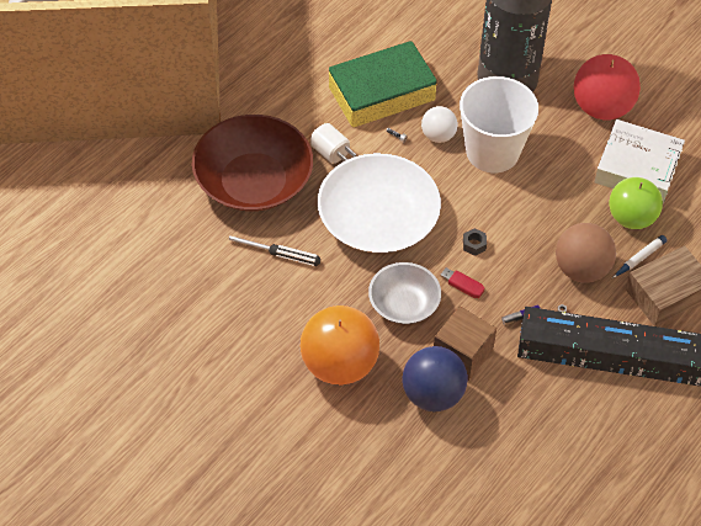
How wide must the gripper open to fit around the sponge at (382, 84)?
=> roughly 0.08 meters
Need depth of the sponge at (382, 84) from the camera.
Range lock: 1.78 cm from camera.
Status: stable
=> That 1.78 cm doesn't fit this picture. I'd estimate 1.78 meters.
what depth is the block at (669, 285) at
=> roughly 1.64 meters
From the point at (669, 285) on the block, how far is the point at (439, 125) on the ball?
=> roughly 0.33 meters
